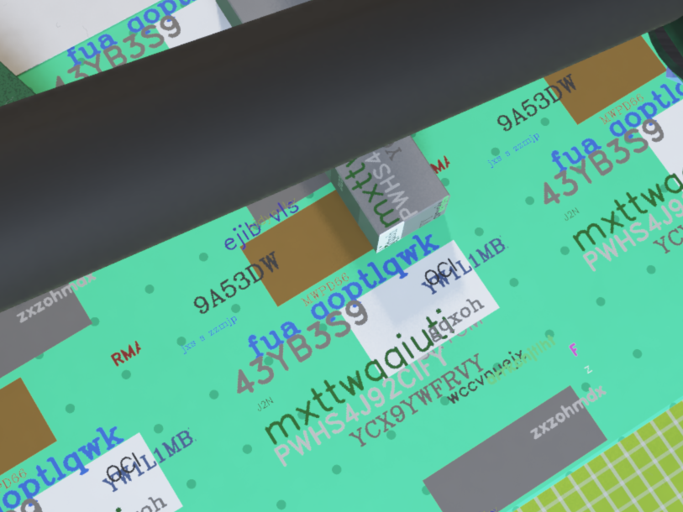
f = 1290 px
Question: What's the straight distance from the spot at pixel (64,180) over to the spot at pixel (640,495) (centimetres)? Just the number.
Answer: 129

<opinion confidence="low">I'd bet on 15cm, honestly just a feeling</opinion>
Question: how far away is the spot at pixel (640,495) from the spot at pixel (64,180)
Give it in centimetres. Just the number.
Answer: 129

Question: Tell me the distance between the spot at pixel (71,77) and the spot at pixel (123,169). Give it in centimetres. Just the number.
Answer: 54

